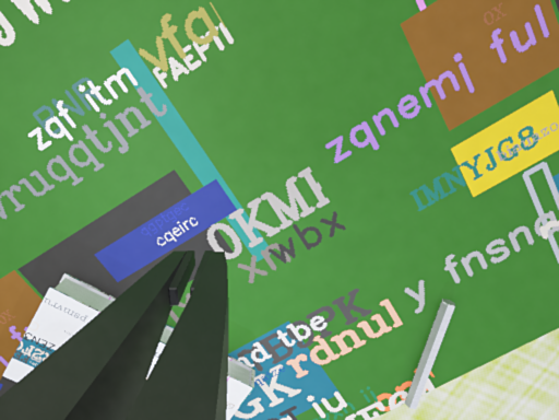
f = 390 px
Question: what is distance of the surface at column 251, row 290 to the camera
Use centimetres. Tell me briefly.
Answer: Estimated at 22.1 centimetres.

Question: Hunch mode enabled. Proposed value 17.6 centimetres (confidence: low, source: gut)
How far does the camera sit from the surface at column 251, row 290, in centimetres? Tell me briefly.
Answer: I'd say 22.1 centimetres.

